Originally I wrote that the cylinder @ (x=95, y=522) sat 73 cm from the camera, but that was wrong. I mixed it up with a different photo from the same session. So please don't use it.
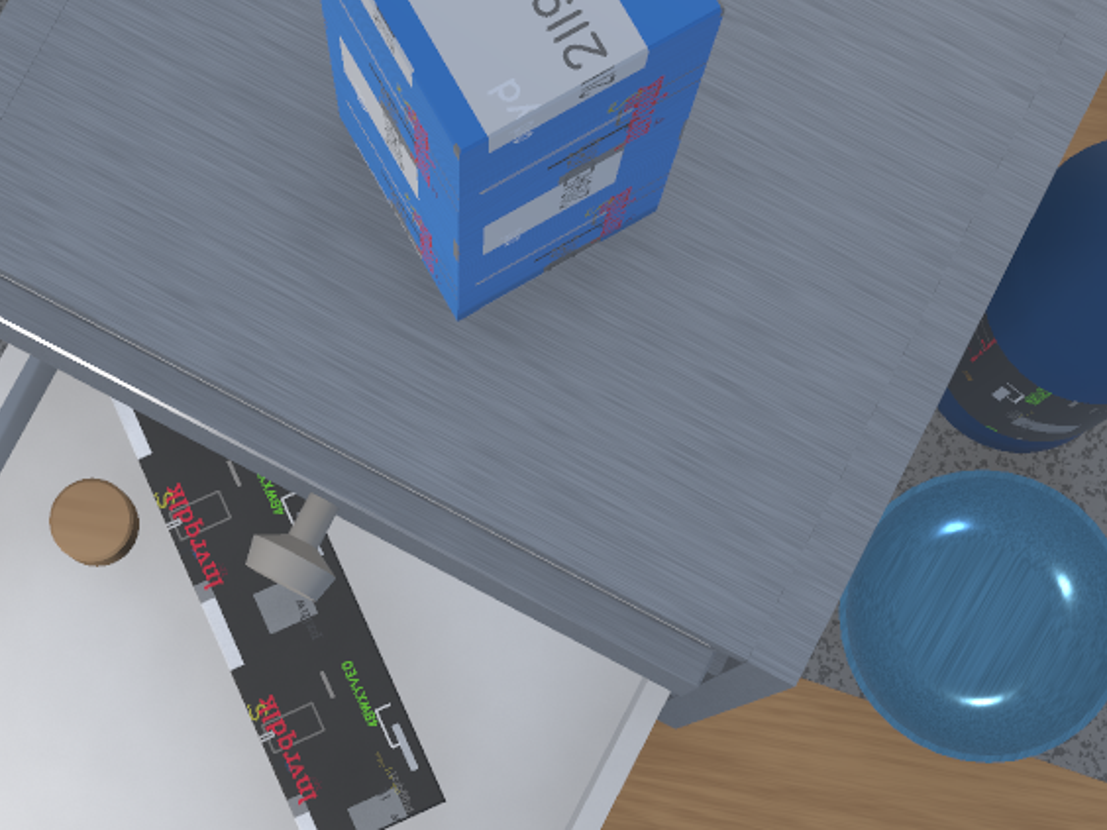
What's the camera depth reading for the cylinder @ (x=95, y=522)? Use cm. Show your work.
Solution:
True size ≈ 3.0 cm
Opposite edges: (58, 495), (130, 549)
Size in the image = √((130 - 58)² + (549 - 495)²) = 90 px
Focal length ≈ 2890 px
Distance from the camera = focal length × true size / size in the image = 2890 × 3.0 / 90 = 96.3 cm
